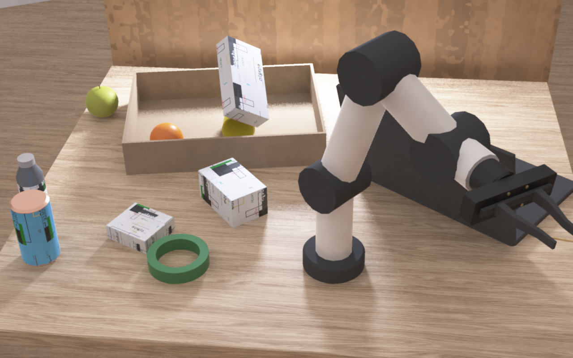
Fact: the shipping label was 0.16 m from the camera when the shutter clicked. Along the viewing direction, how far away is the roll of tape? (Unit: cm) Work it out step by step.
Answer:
Real size ≈ 10.3 cm
Edge pixels: (148, 262), (208, 254)
Size in the image = √((208 - 148)² + (262 - 254)²) = 61 px
Focal length ≈ 870 px
Depth = focal length × real size / size in the image = 870 × 10.3 / 61 = 146.9 cm
